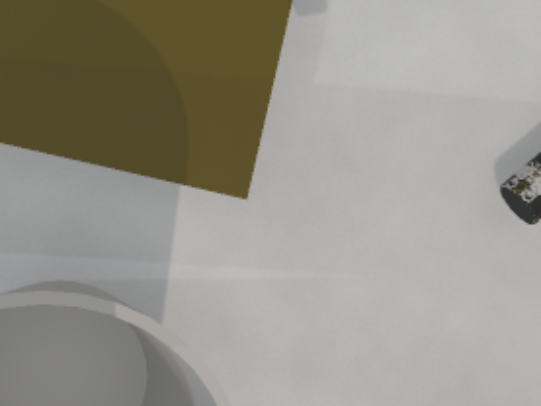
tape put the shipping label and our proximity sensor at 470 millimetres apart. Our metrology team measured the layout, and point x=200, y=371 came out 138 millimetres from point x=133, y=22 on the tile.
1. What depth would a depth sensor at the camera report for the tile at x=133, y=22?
around 310 millimetres
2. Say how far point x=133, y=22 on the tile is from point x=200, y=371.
138 millimetres
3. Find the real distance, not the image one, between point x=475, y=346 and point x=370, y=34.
around 119 millimetres
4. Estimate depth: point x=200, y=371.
around 214 millimetres
